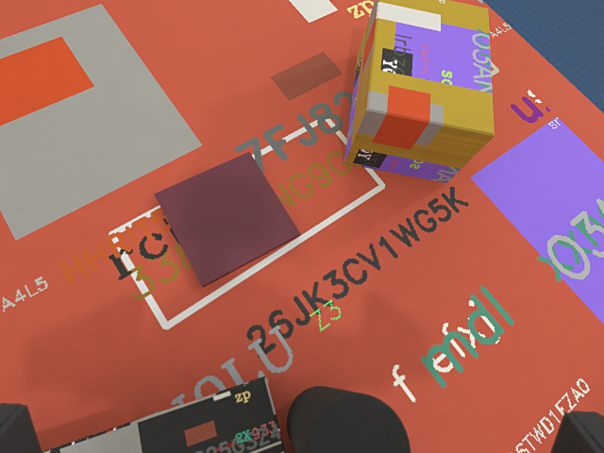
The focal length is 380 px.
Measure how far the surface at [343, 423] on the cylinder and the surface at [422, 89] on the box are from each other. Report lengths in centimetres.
I'd say 14.9 cm.
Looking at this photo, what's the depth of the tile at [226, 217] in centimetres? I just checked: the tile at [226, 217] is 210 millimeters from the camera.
21 cm from the camera.
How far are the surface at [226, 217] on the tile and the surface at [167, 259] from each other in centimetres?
It comes to 3.8 cm.
